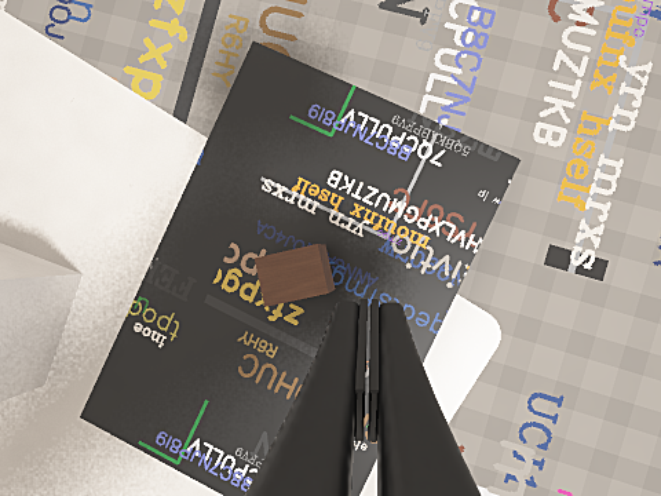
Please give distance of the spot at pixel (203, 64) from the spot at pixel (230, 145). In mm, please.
49 mm.
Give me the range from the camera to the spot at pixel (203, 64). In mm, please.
211 mm.
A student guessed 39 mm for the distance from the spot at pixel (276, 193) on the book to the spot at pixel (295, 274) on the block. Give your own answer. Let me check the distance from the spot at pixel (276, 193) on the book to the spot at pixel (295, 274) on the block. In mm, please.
43 mm.
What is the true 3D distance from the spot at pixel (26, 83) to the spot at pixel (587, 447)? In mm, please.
323 mm.
